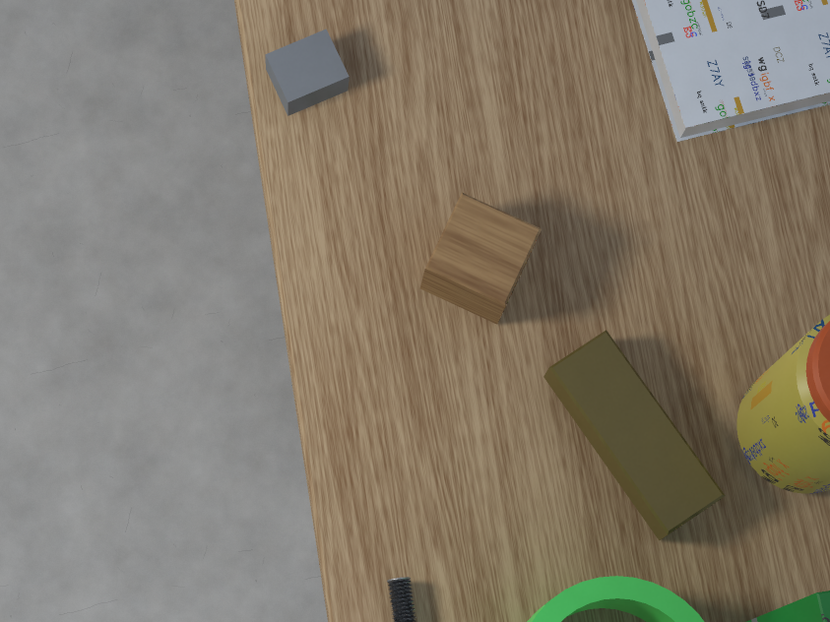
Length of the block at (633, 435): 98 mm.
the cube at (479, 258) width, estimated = 43 mm
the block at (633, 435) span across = 38 mm
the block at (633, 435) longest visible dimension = 98 mm
